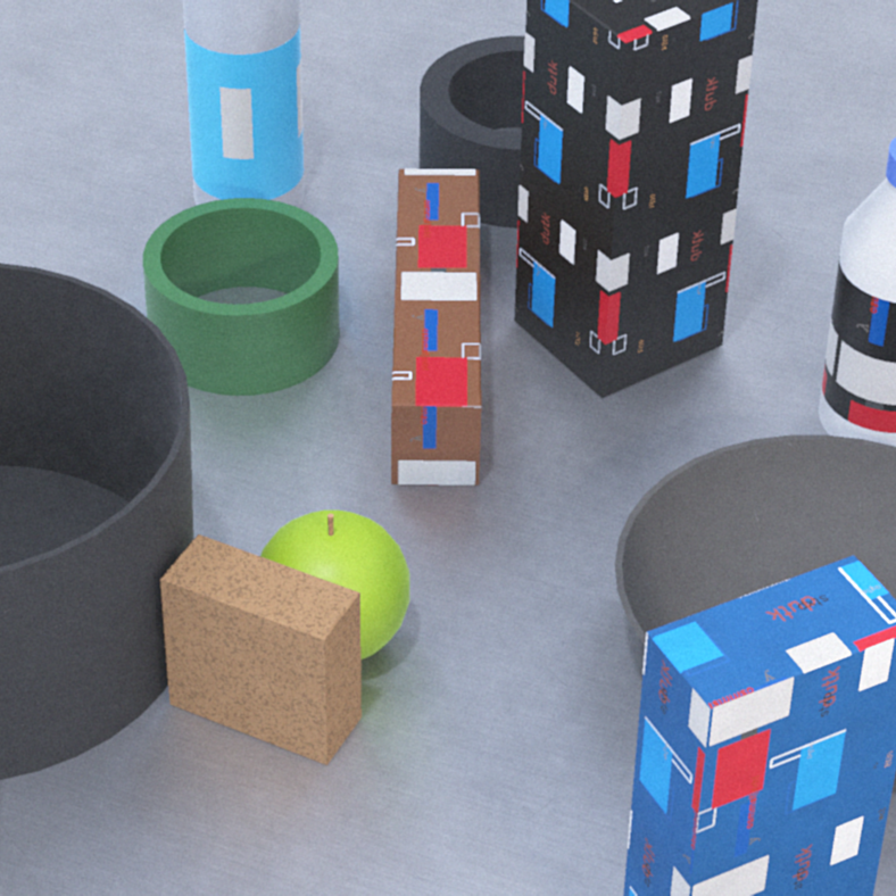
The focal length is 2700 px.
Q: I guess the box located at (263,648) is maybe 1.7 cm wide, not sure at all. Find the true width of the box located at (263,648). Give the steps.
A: Distance ≈ 108.6 cm
Endpoints: (163, 613), (360, 685)
Apparent size = √((360 - 163)² + (685 - 613)²) = 210 px
Physical size = distance · apparent size / focal length = 108.6 · 210 / 2700 = 8.4 cm
